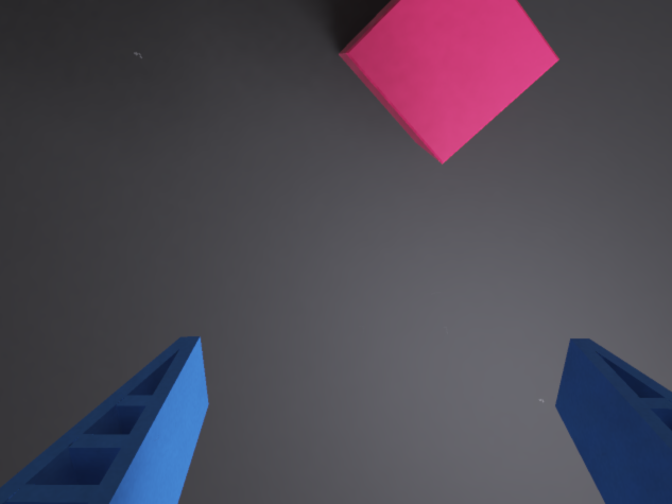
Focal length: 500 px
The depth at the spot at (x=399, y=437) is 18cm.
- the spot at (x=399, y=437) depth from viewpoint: 18cm.
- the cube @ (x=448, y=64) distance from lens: 10.4cm.
